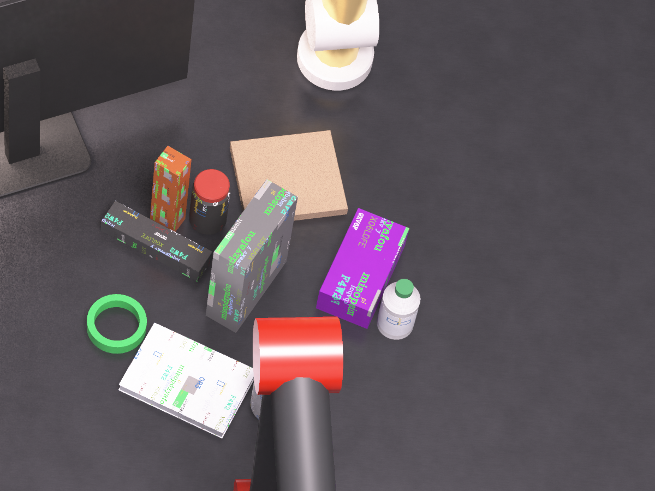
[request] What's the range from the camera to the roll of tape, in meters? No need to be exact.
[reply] 4.5 m
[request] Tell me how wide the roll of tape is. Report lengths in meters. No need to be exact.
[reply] 0.1 m
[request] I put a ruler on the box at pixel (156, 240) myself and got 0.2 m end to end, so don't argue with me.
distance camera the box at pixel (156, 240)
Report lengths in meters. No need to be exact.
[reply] 4.6 m
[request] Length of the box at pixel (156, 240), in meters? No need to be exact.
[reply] 0.2 m
